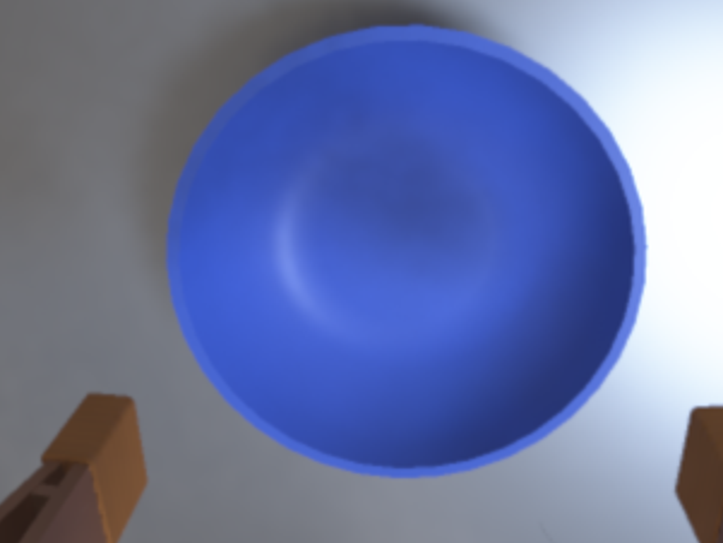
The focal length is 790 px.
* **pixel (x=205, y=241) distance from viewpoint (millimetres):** 179
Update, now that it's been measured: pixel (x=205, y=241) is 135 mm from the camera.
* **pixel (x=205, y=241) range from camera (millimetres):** 135
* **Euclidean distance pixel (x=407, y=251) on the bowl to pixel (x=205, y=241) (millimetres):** 37
